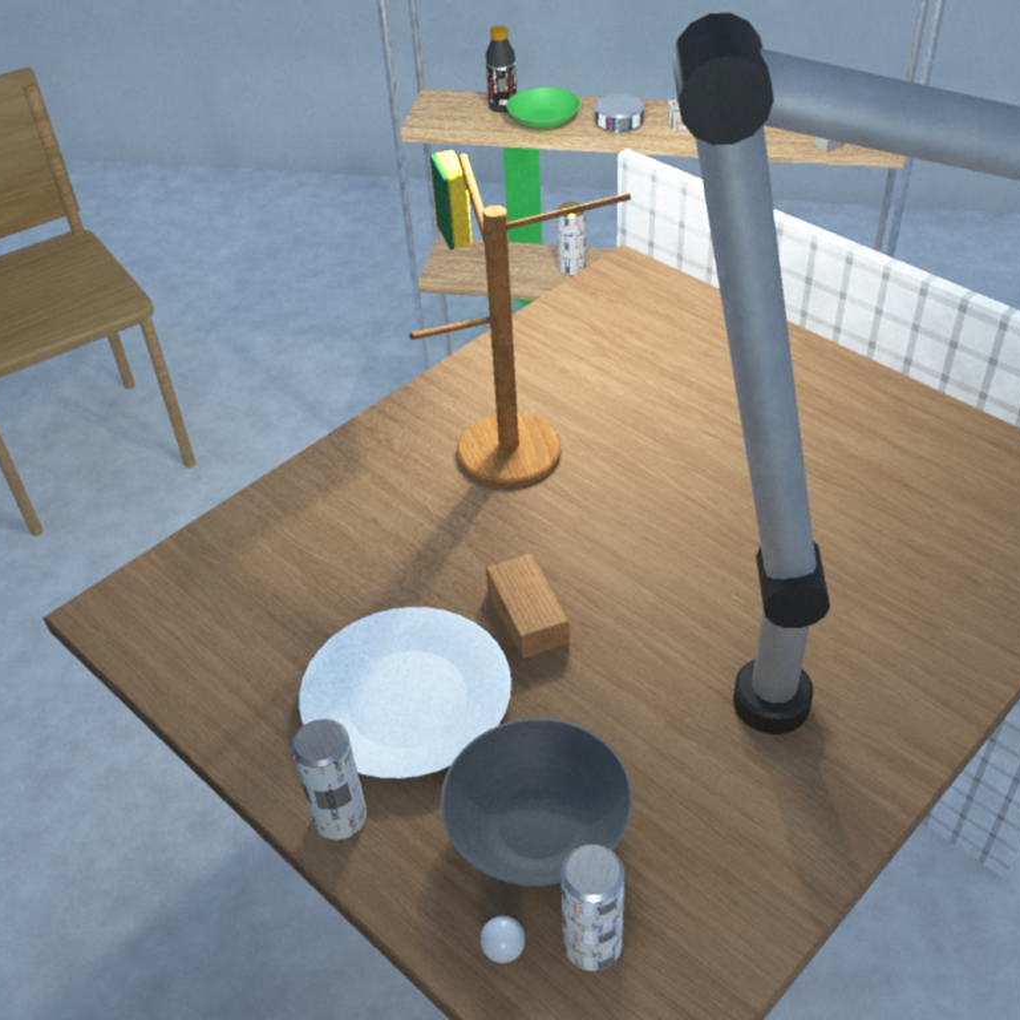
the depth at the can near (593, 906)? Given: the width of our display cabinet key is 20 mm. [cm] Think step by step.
Actual size ≈ 5.0 cm
Edges: (562, 907), (622, 907)
Size in pixels = 622 − 562 = 60 px
Focal length ≈ 1230 px
Distance = focal length × actual size / size in pixels = 1230 × 5.0 / 60 = 102.5 cm
